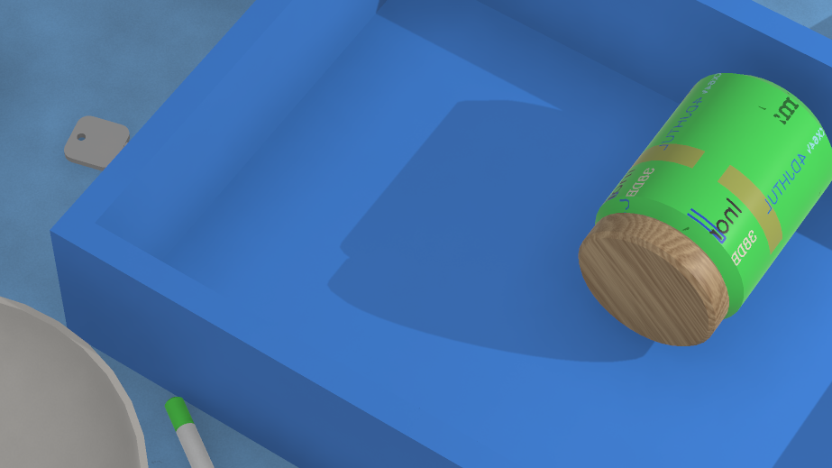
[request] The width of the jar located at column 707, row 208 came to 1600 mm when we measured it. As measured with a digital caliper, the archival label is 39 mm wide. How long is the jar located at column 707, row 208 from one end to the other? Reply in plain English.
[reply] Around 117 mm long.
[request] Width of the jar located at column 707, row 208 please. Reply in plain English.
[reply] 1600 mm can't be right. It looks like about 69 mm.
